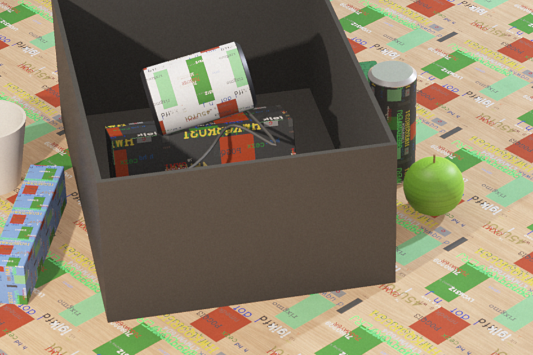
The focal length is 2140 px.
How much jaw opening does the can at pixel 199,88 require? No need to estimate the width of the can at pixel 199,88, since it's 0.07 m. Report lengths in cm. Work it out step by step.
Actual span = 7.0 cm, as given
No estimate is needed, so the answer is 7.0 cm.
